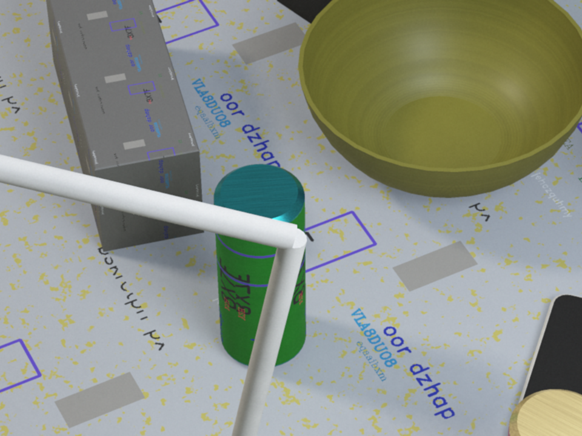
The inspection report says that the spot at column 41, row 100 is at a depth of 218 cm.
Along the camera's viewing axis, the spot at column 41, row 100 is 218 cm out.
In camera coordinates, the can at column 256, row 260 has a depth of 185 cm.
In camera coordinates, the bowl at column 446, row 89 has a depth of 217 cm.
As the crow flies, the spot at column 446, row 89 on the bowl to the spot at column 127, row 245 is 35 cm.
